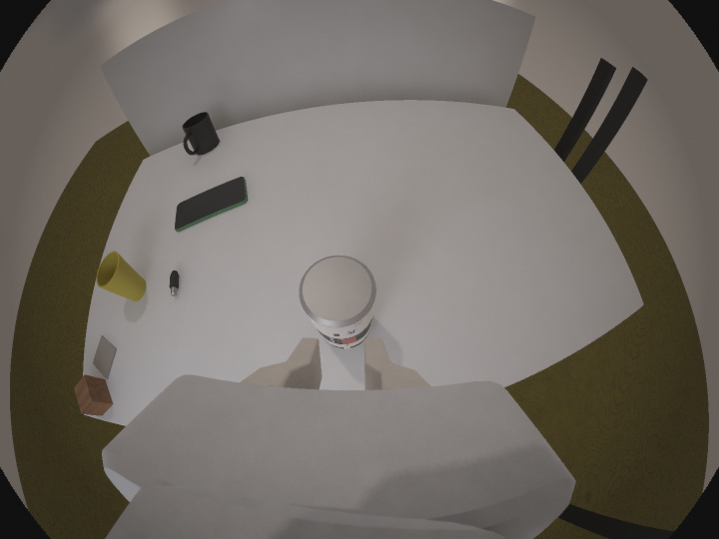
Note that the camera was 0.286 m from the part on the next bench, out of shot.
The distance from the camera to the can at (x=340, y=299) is 0.205 m.
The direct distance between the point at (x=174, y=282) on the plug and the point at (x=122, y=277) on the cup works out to 0.094 m.
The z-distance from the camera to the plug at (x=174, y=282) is 0.33 m.
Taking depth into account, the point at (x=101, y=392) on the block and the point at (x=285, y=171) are 0.535 m apart.
